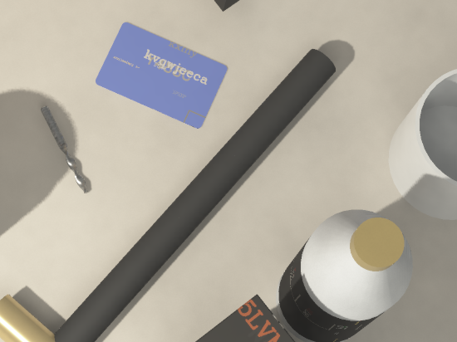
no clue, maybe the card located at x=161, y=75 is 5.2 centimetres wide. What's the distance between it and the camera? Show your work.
Actual size ≈ 5.4 cm
Edges: (147, 106), (175, 43)
Size in pixels = √((175 − 147)² + (106 − 43)²) = 69 px
Focal length ≈ 1420 px
Depth = focal length × actual size ÷ size in pixels = 1420 × 5.4 ÷ 69 = 111.1 cm
